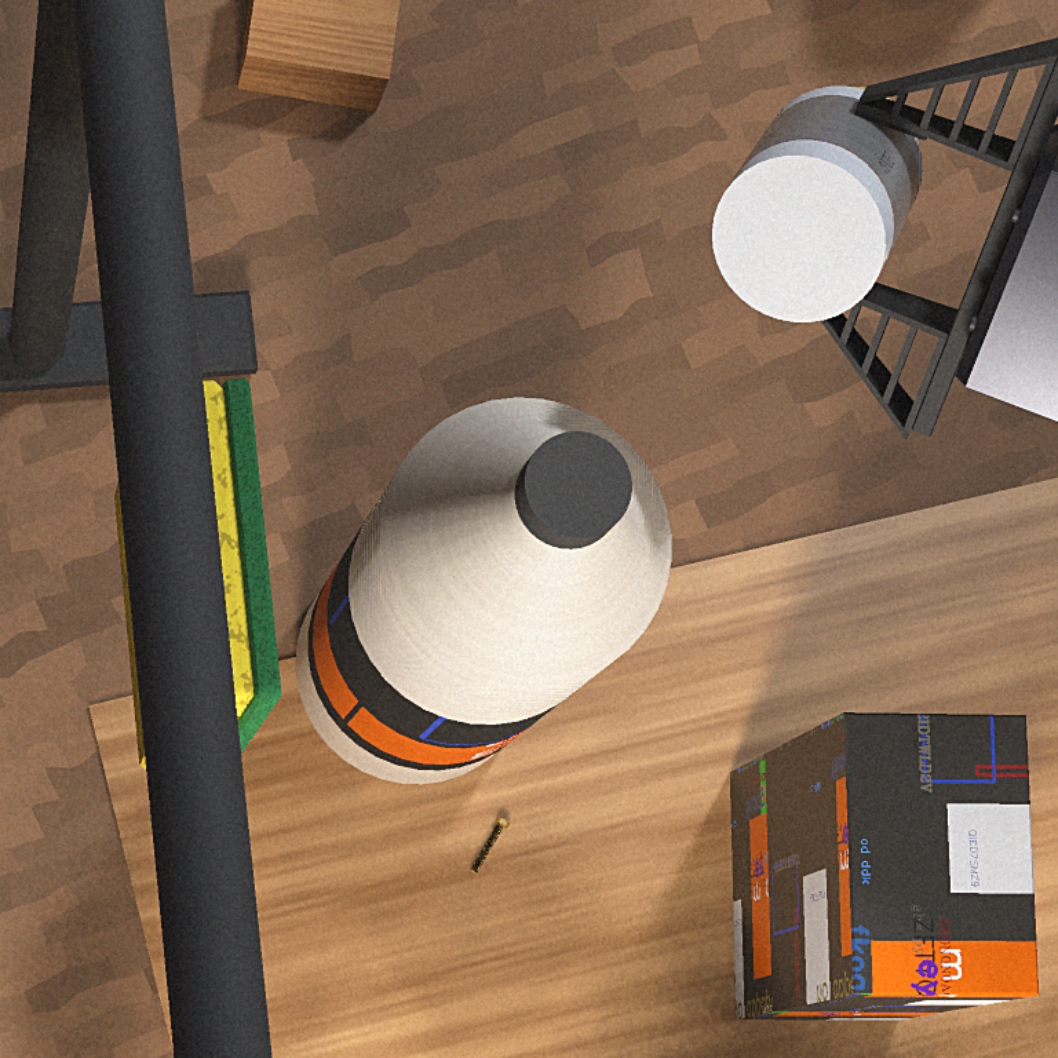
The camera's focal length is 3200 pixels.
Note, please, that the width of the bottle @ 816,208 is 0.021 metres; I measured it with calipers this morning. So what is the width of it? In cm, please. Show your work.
True size = 2.1 cm (from the question)
Answer: 2.1 cm
